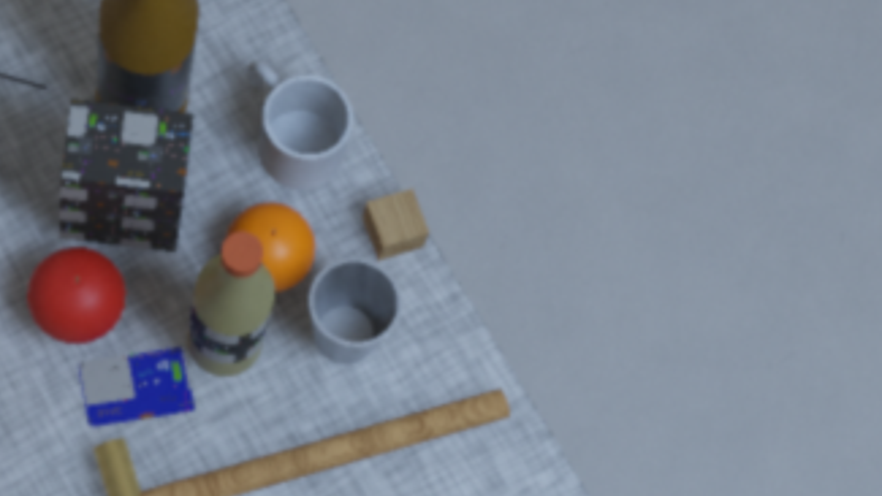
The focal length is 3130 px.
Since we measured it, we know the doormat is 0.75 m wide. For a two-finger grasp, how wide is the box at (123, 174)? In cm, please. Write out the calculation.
Depth ≈ 237.0 cm
Opposite edges: (64, 168), (183, 182)
Size in pixels = √((183 − 64)² + (182 − 168)²) = 120 px
Actual size = depth × size in pixels ÷ focal length = 237.0 × 120 ÷ 3130 = 9.1 cm
